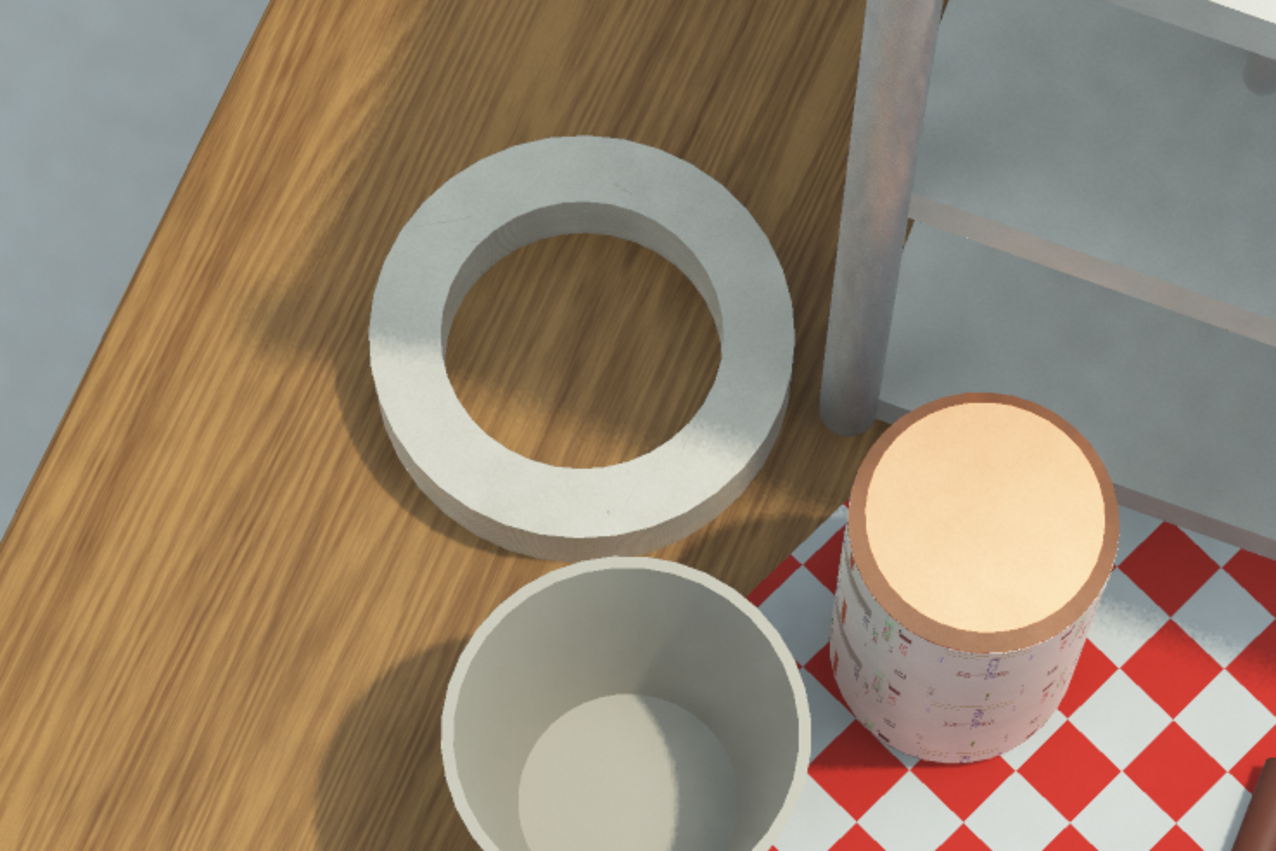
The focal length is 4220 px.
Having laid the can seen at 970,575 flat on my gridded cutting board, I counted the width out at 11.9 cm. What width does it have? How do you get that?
Physical size = 11.9 cm (from the question)
So the width is 11.9 cm.
